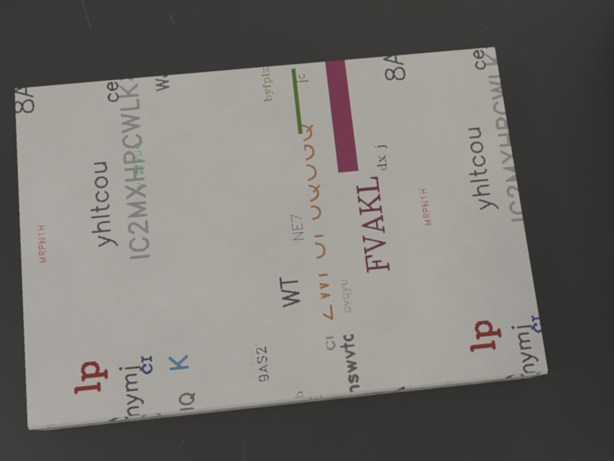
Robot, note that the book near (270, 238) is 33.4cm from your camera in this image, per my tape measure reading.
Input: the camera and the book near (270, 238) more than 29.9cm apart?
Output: yes
